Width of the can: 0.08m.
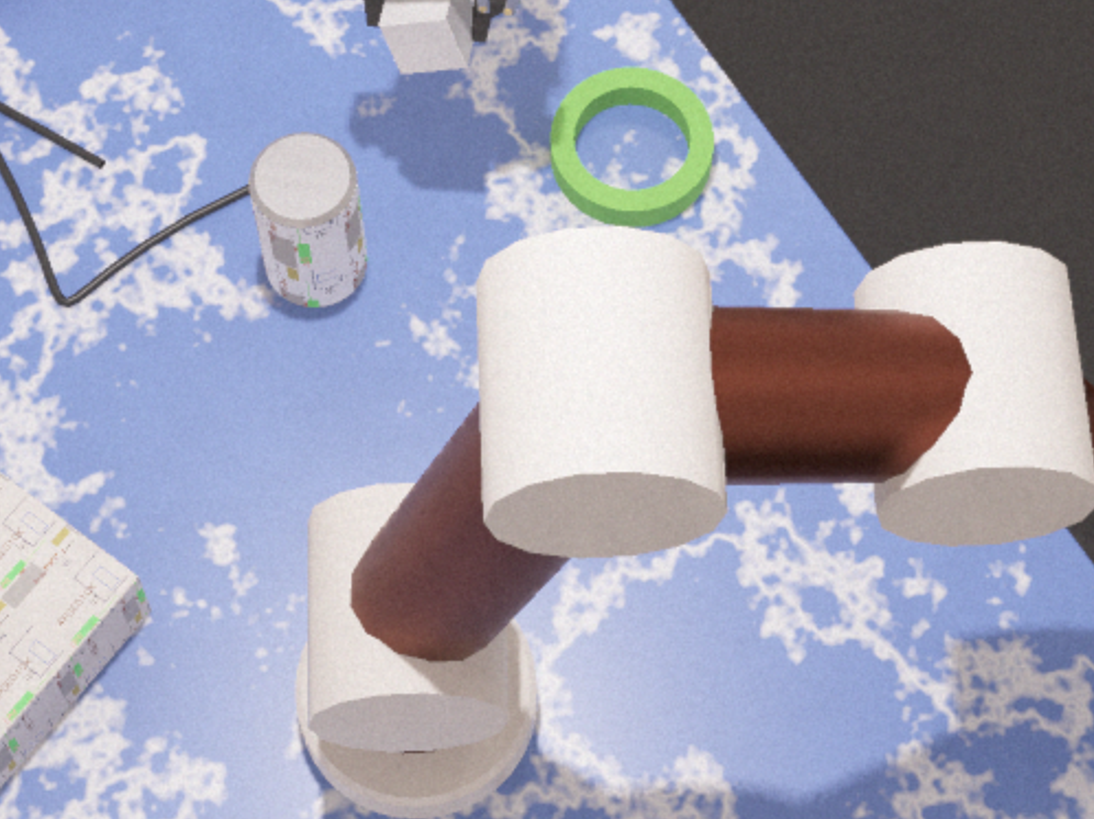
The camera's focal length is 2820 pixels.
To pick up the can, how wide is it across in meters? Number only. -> 0.08
